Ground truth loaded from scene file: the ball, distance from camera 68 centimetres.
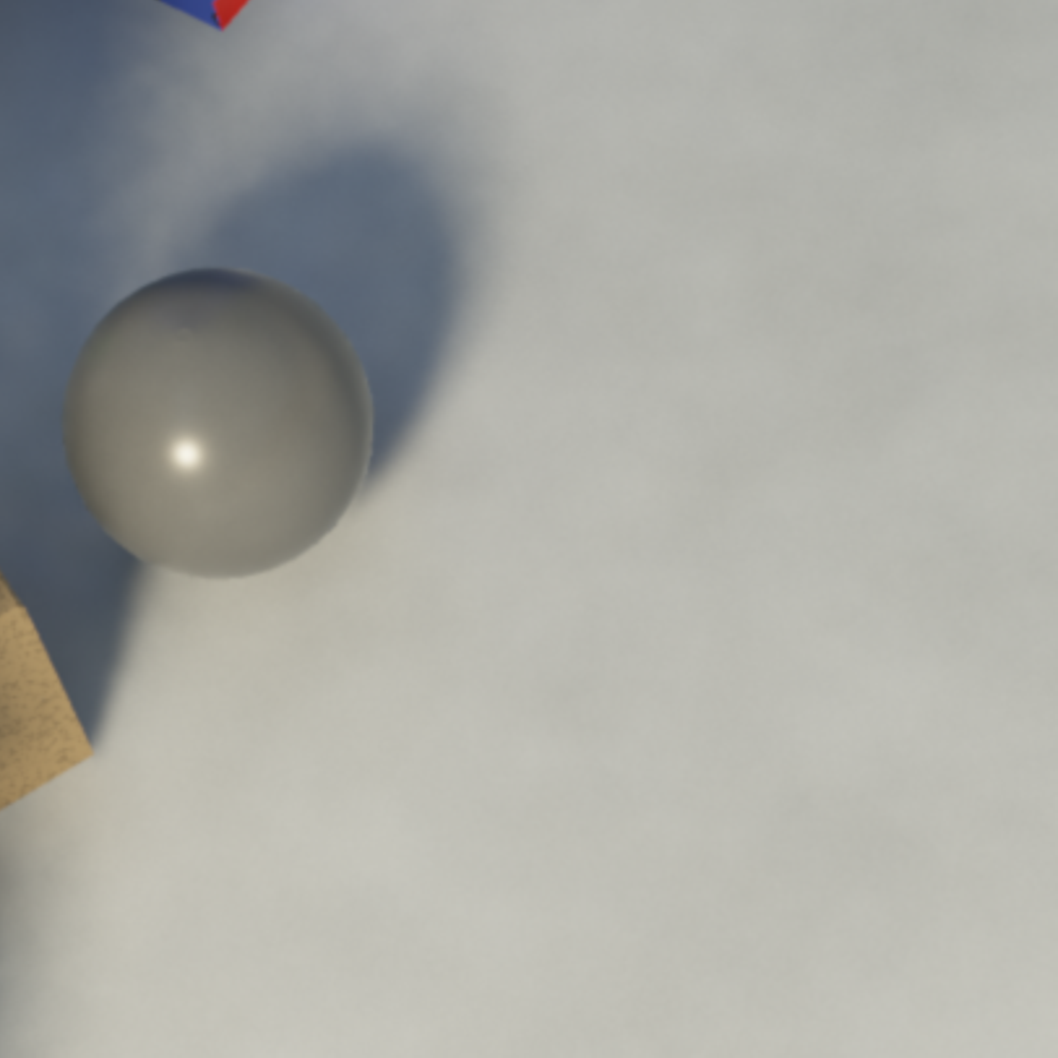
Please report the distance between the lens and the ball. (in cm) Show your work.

Depth: about 68.0 cm (from the question)
There's nothing to calculate: the depth is 68.0 cm.
